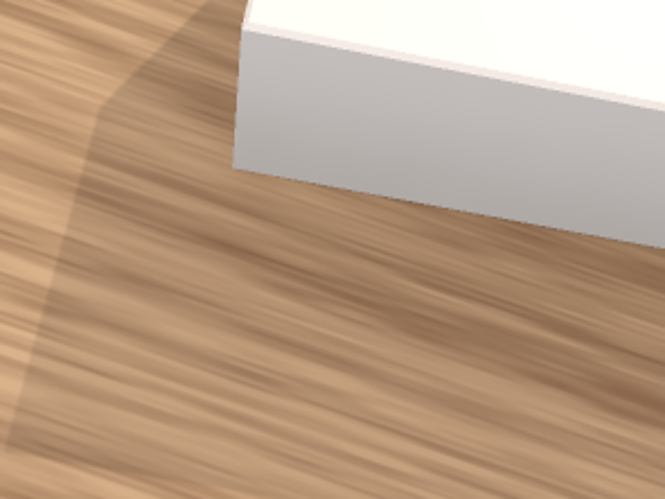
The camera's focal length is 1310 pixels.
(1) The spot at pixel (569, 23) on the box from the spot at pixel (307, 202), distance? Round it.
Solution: 0.05 m
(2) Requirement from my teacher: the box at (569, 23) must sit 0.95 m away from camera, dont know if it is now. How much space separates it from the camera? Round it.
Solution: 0.18 m
